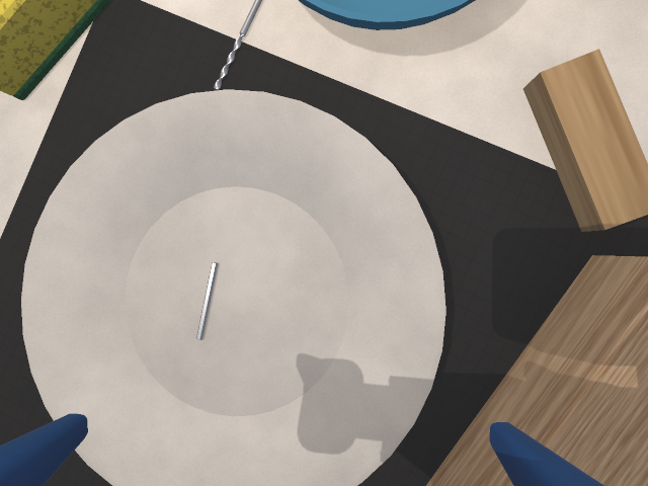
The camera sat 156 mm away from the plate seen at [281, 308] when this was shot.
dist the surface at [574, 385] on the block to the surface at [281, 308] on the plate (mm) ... 102
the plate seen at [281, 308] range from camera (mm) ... 156
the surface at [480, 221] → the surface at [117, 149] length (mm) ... 147
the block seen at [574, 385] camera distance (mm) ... 114
